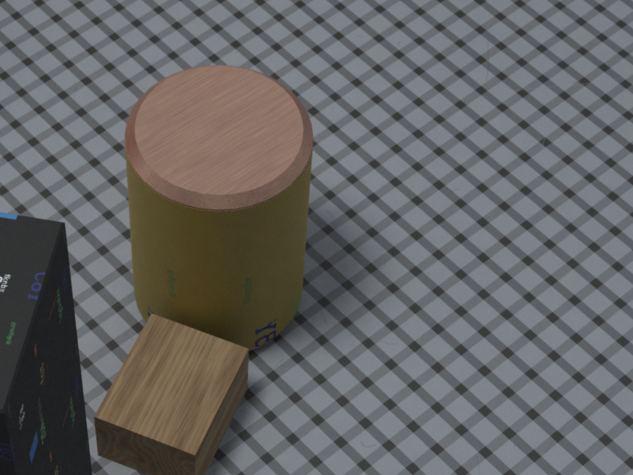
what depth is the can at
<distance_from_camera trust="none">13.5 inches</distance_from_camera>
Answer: 26.5 inches.
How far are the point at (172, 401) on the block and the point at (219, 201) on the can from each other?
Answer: 3.5 inches.
